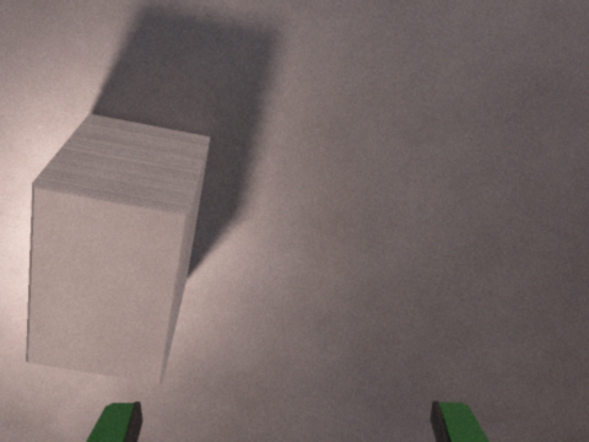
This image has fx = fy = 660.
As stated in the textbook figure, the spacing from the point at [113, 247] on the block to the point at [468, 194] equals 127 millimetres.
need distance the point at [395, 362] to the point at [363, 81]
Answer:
It comes to 118 millimetres.
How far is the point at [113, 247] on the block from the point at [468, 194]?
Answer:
I get 127 millimetres.
